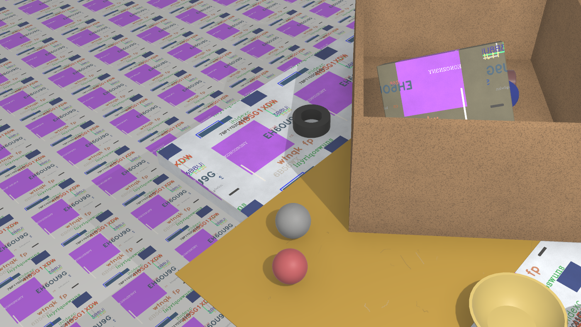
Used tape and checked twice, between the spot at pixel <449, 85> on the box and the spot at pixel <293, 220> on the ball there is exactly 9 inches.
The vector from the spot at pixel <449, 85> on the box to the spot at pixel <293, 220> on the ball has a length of 9 inches.
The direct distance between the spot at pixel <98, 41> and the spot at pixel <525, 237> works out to 67 inches.
